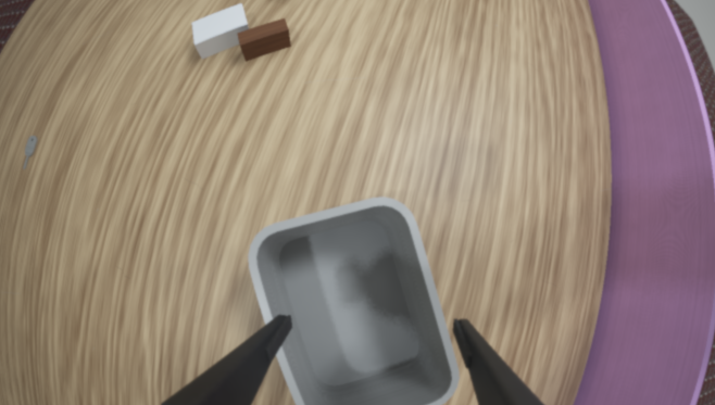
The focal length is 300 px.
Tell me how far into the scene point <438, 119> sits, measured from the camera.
11.2in.
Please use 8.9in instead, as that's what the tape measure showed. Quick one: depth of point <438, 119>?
8.9in.
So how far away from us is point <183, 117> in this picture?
8.2in.
